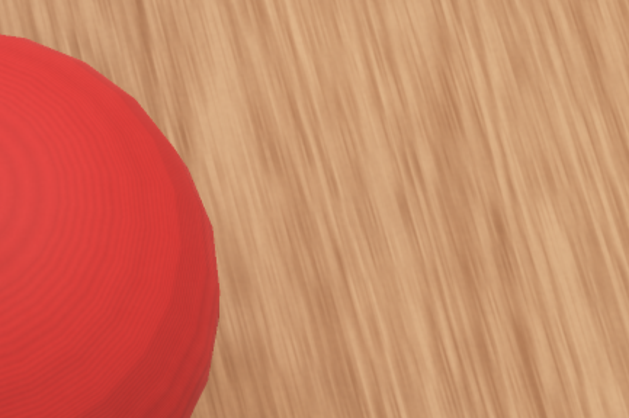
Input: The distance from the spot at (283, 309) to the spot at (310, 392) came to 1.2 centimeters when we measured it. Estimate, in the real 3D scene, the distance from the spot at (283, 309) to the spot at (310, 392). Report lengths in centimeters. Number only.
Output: 1.2
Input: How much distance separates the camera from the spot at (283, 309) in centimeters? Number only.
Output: 43.8
